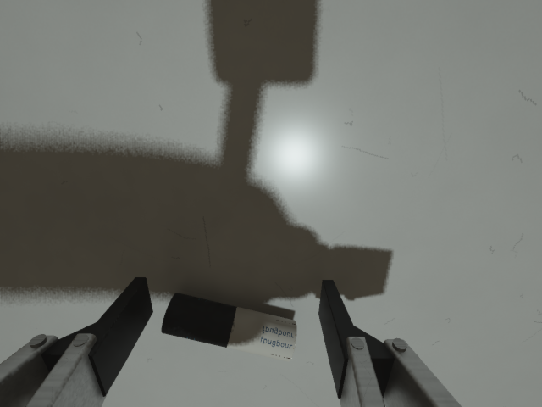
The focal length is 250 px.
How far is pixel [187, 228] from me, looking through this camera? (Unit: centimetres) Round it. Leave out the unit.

13

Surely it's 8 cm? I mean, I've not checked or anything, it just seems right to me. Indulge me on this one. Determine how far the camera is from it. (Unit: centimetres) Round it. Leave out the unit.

13

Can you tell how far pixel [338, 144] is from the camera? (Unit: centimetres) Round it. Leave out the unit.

12

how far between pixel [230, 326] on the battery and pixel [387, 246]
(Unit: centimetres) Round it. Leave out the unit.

9

